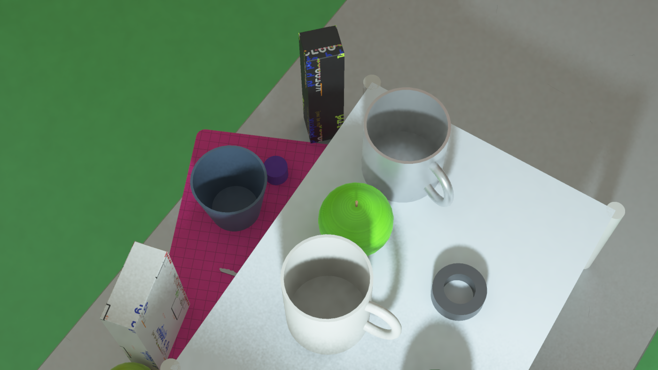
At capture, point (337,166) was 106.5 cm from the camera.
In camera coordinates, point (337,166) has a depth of 106.5 cm.
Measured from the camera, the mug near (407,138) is 107.5 cm away.
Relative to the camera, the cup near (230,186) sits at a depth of 121.9 cm.
